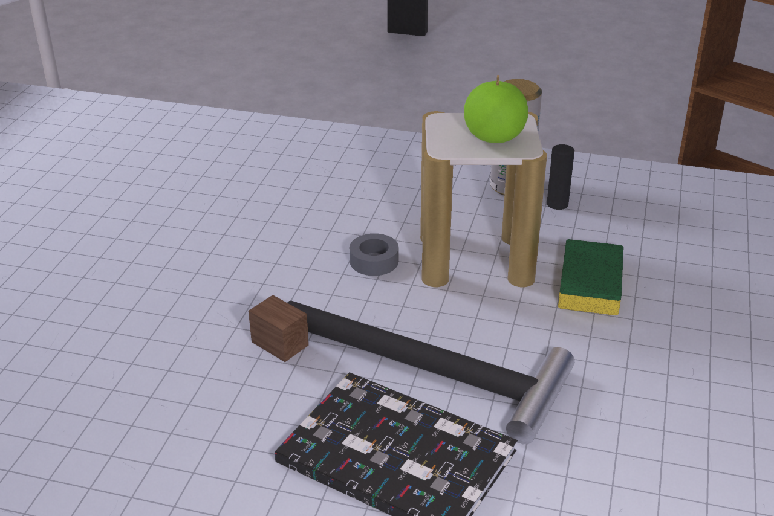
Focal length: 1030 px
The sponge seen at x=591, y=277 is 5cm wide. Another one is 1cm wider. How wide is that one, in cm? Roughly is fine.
6cm
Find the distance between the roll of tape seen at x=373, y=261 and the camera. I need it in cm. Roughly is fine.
around 90cm
